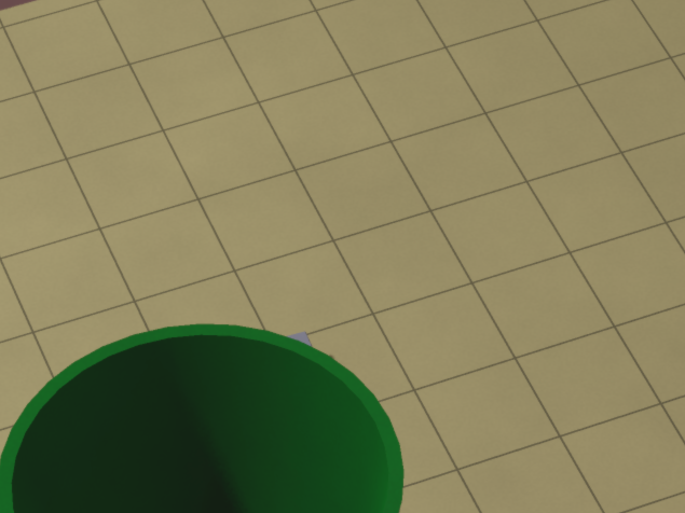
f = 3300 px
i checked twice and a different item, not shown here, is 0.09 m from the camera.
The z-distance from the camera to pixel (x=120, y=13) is 0.849 m.
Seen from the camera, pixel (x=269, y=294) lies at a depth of 0.783 m.
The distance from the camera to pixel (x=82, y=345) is 0.774 m.
